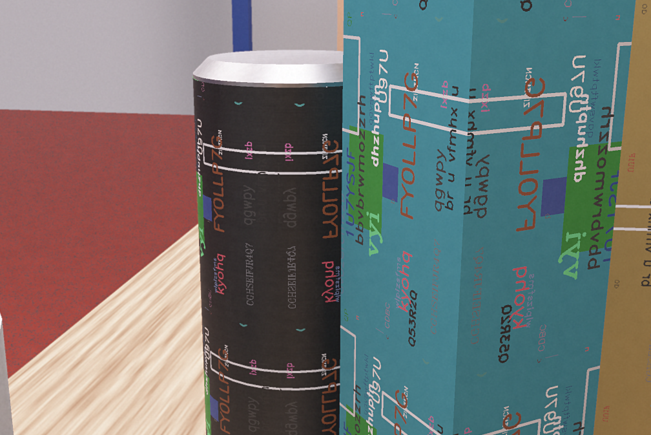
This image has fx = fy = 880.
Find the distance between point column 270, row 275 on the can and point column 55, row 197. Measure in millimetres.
Looks like 3105 millimeters.
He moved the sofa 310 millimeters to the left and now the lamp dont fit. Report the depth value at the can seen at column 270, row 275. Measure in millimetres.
Approximately 223 millimeters.
